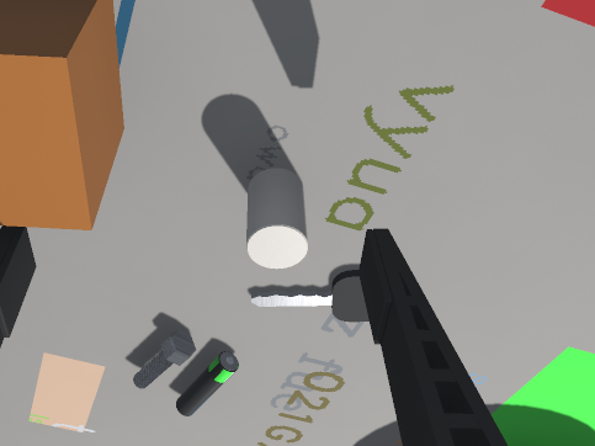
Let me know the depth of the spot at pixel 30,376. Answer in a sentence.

The spot at pixel 30,376 sits 28.9 cm from the camera.

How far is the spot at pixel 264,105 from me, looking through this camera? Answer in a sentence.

In camera coordinates, the spot at pixel 264,105 has a depth of 19.6 cm.

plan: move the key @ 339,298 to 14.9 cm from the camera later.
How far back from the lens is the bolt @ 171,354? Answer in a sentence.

Along the camera's viewing axis, the bolt @ 171,354 is 26 cm out.

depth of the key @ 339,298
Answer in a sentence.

The distance from the camera to the key @ 339,298 is 25.3 cm.

